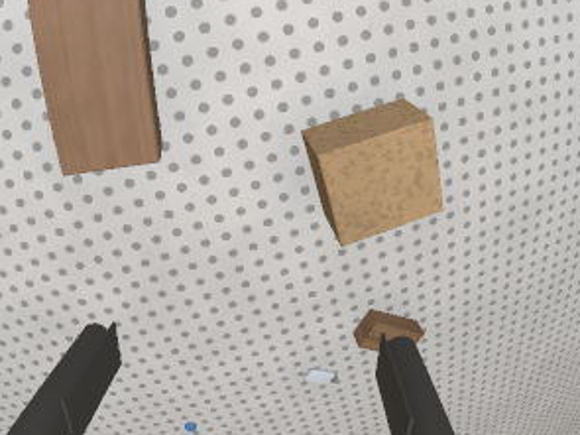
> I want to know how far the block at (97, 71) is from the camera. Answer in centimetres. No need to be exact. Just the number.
20
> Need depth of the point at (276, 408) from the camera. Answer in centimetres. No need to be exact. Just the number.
40
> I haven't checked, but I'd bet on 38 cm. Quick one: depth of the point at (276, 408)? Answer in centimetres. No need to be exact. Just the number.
40
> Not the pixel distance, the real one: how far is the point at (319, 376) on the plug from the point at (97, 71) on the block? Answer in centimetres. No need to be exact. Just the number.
29
